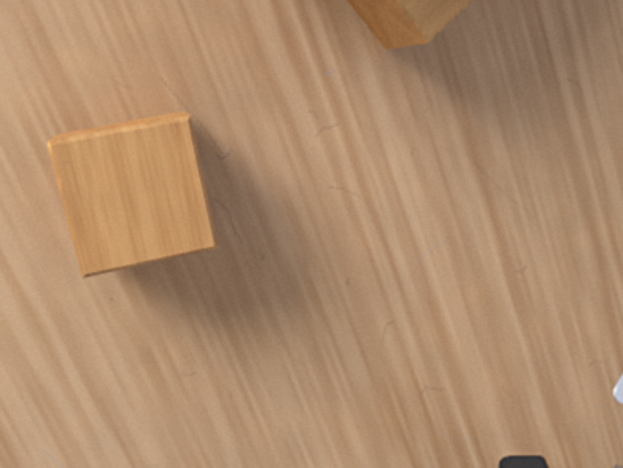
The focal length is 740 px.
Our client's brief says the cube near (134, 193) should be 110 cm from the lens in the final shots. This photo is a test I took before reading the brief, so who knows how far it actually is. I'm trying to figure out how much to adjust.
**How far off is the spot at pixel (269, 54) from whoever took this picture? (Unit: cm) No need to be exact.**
18 cm

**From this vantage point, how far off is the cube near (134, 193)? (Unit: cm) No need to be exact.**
15 cm

